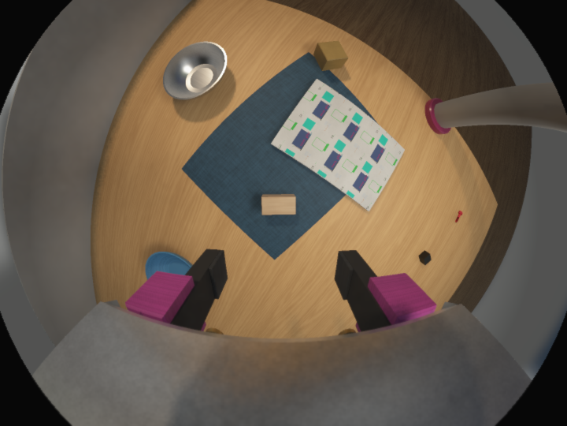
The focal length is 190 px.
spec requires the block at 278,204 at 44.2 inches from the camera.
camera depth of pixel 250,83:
11.1 inches
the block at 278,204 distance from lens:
12.1 inches
